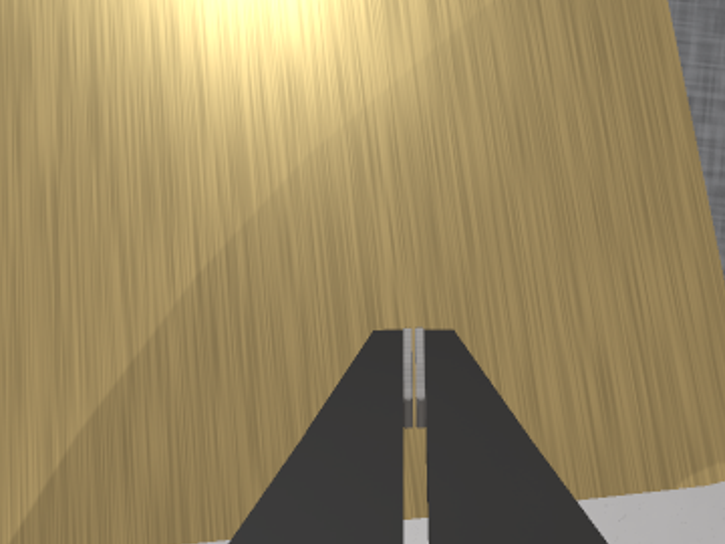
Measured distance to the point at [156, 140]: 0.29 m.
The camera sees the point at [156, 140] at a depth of 0.29 m.
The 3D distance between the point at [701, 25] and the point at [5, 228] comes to 0.293 m.
